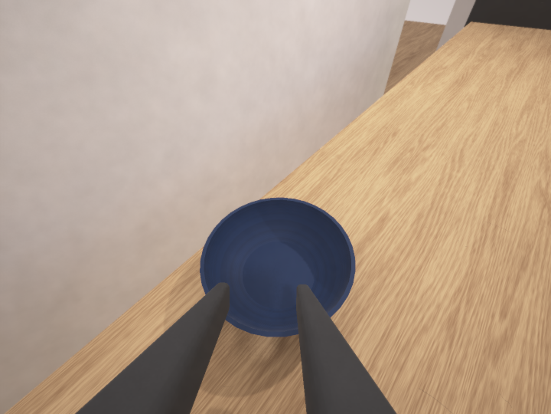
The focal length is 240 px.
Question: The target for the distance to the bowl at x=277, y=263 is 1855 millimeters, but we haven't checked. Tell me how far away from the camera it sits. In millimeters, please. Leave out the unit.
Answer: 214

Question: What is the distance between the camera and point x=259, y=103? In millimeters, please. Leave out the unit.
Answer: 475

